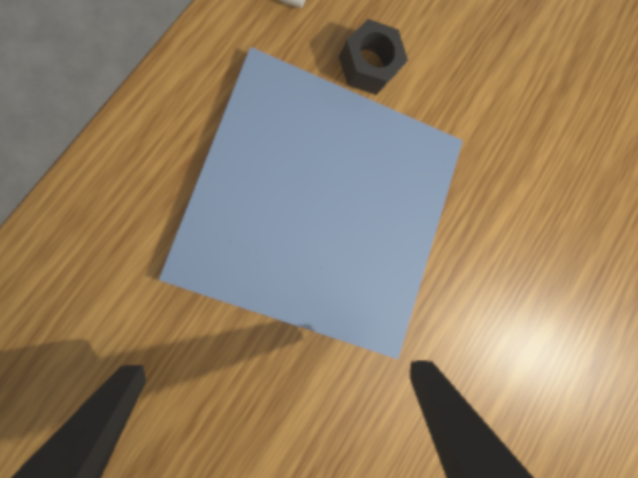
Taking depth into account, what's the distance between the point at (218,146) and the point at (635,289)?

~0.226m

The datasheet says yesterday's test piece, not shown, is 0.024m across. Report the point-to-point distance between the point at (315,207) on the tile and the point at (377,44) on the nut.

~0.083m

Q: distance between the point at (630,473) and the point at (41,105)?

~0.986m

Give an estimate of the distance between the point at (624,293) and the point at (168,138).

~0.241m

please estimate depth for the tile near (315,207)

~0.165m

